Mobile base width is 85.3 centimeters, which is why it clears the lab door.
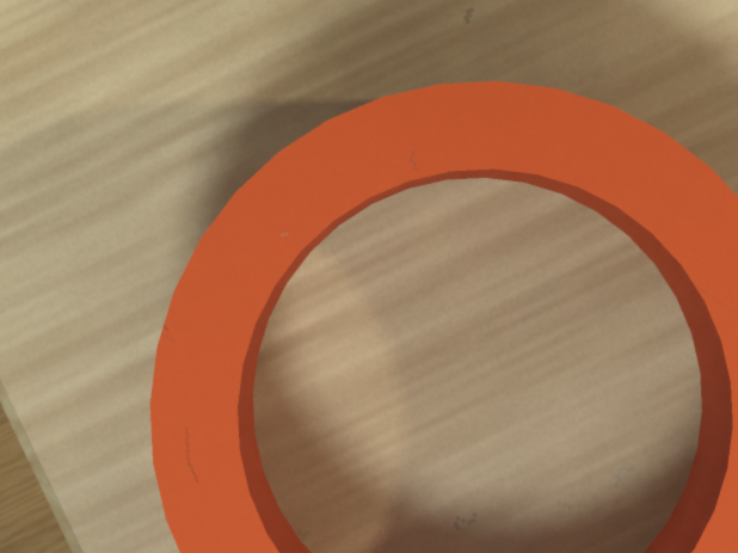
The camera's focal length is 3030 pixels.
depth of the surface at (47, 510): 129 centimeters
